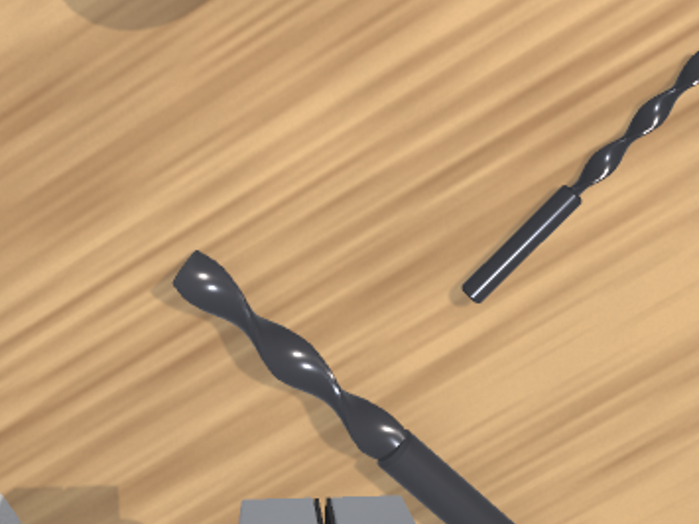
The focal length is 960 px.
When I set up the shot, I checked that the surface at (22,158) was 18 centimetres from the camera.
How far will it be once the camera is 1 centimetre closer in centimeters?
Going by the figure you gave, it's 17 centimetres.
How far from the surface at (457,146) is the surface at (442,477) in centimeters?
It comes to 6.8 centimetres.
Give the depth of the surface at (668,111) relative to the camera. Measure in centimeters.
The camera is 18.9 centimetres from the surface at (668,111).
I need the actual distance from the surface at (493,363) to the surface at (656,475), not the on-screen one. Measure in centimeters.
Straight line: 4.6 centimetres.
